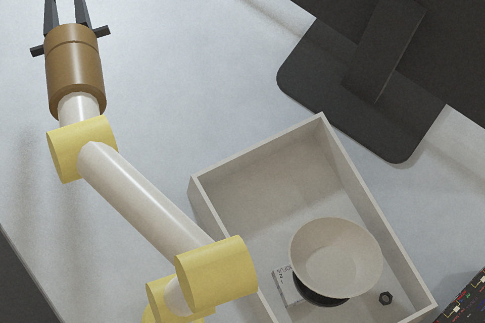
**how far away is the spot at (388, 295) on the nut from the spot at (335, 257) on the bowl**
Approximately 10 cm

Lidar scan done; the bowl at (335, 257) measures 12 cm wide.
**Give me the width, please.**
12 cm

